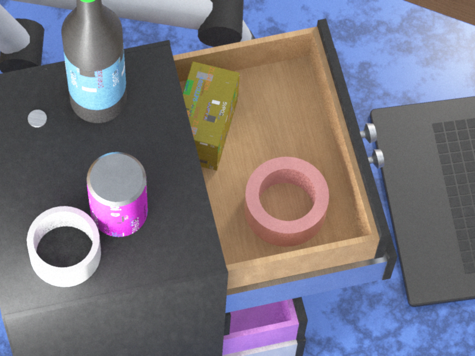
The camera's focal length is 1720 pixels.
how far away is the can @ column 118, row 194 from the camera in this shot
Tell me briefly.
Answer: 2.13 m or so.
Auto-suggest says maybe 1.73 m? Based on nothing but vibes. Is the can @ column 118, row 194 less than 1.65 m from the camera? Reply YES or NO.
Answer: NO
